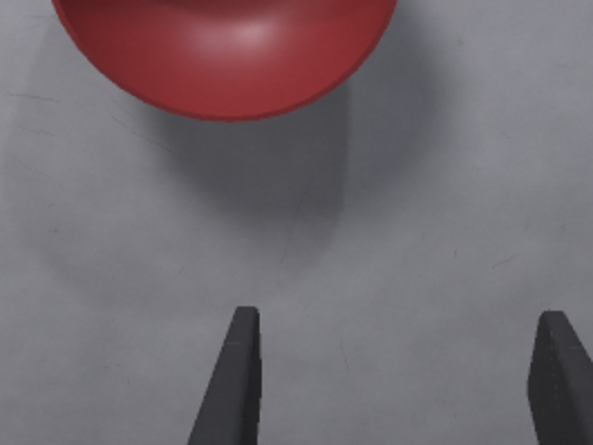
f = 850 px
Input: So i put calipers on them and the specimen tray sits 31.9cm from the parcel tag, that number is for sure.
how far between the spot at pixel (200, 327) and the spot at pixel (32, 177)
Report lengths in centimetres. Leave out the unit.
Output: 13.5
